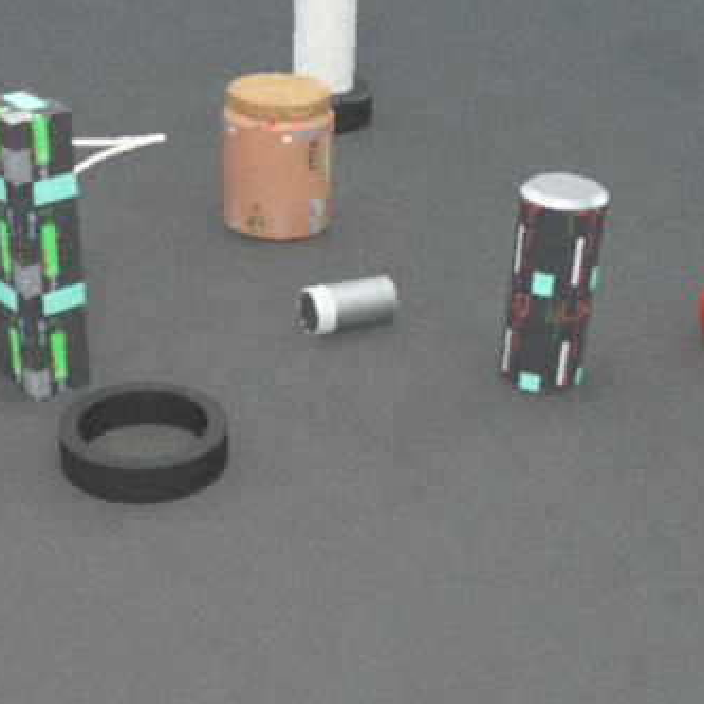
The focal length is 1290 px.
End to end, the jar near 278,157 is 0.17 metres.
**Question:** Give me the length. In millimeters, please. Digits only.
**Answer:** 170

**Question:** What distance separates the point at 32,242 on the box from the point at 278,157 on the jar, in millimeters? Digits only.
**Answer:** 377

